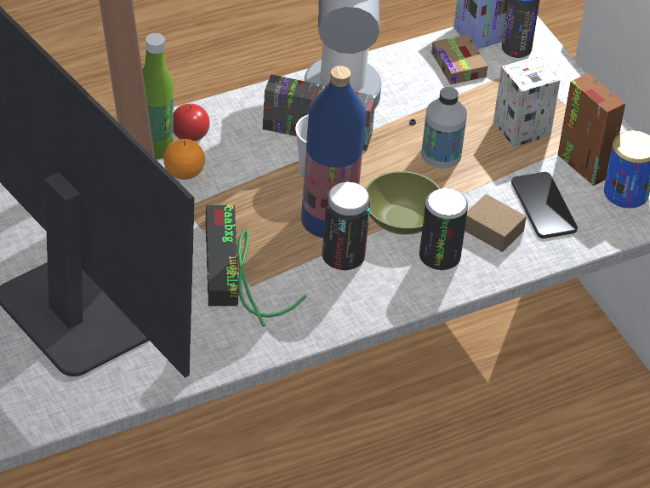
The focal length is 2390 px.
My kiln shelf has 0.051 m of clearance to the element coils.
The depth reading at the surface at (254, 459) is 4.29 m.
